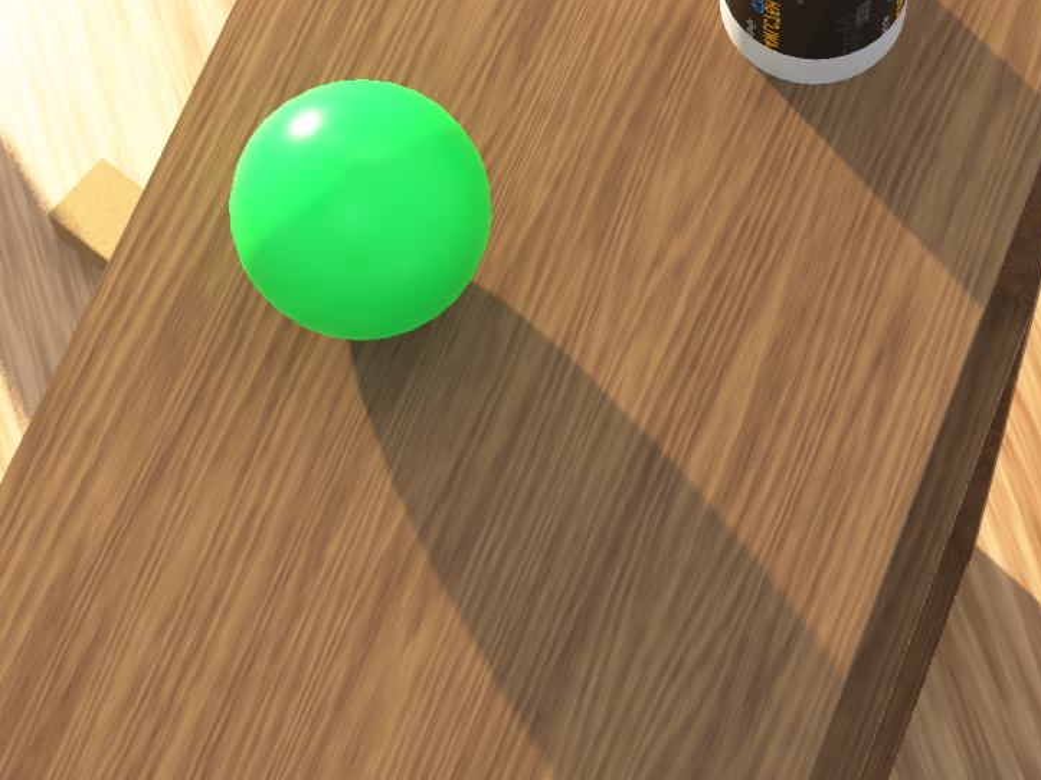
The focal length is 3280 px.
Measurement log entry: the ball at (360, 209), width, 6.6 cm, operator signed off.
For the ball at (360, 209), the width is 6.6 cm.
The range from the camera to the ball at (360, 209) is 81.3 cm.
